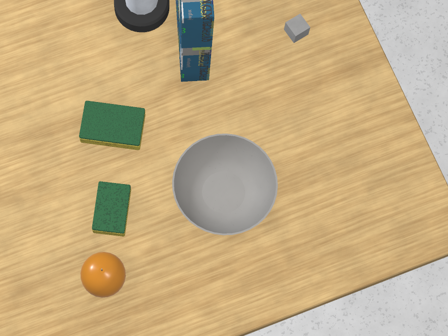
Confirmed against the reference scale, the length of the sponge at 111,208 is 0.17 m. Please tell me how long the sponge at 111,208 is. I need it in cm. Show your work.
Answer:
Actual span = 17.0 cm (from the question)
There's nothing to calculate: the length is 17.0 cm.
